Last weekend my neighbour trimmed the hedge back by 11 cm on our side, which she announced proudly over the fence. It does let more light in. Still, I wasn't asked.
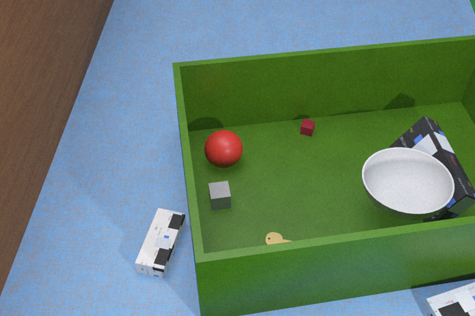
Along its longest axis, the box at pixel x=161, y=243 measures 10.9 cm.
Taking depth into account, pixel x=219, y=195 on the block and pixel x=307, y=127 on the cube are 23.7 cm apart.
